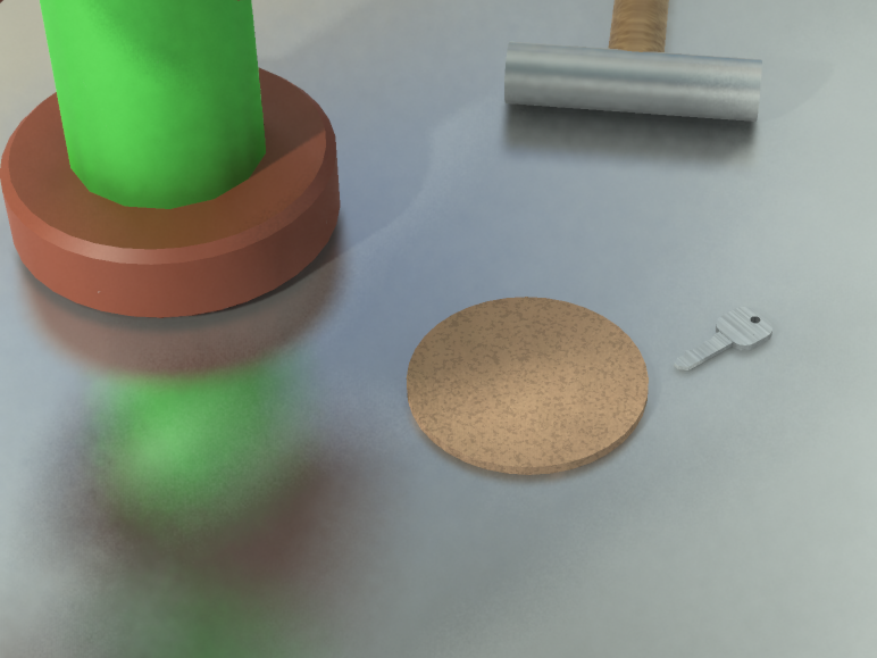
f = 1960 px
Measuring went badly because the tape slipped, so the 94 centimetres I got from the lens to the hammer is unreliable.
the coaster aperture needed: 9 centimetres
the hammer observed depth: 85 centimetres
